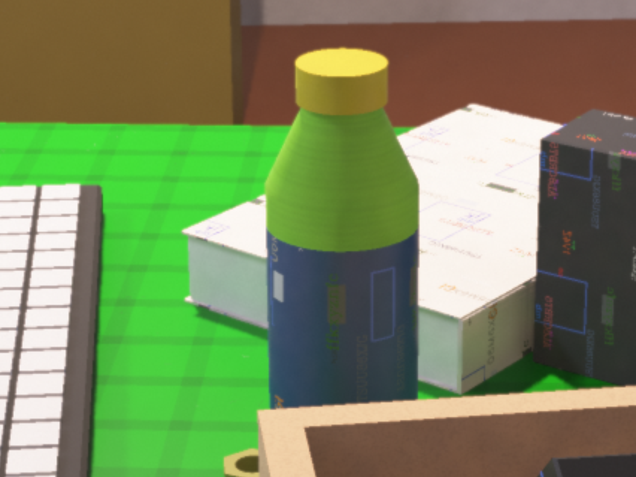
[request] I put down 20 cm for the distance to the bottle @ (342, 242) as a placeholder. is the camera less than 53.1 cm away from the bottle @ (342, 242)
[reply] no
